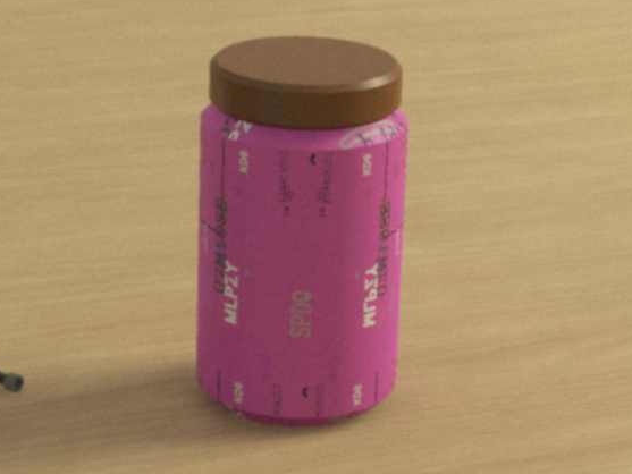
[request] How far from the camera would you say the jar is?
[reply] 75 cm
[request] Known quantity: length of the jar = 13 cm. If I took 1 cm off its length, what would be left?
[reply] 12 cm
